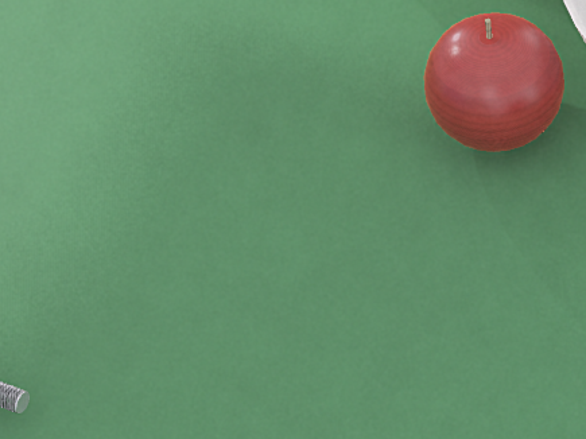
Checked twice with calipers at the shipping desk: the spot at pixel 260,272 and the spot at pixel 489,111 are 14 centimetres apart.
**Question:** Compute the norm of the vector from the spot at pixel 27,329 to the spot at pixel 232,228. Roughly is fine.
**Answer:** It comes to 11 centimetres.

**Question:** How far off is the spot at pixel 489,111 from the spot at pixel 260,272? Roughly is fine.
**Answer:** The stated value is 14 centimetres.

